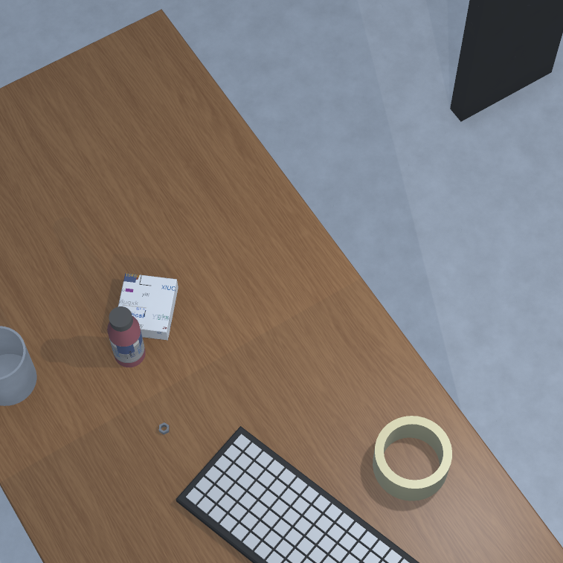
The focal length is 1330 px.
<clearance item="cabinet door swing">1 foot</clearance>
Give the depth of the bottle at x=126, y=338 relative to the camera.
Maybe 6 feet.

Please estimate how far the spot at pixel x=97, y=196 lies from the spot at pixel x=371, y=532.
Close to 2 feet.

